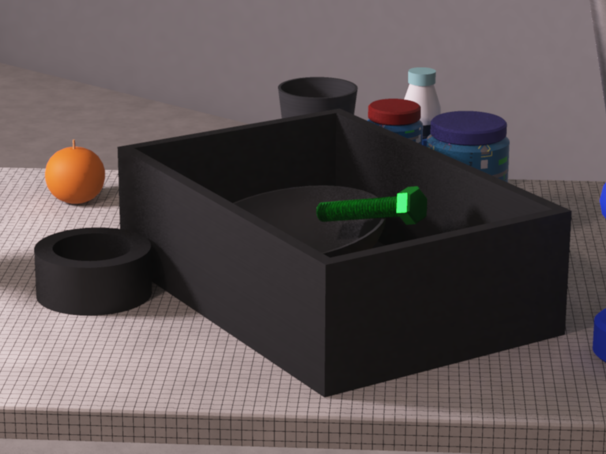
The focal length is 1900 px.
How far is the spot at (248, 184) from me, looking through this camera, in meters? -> roughly 1.95 m
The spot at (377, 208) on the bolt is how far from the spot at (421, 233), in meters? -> roughly 0.09 m
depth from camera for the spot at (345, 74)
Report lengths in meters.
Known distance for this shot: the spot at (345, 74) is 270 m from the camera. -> Roughly 4.95 m. The 270 m figure must have the wrong number or unit.
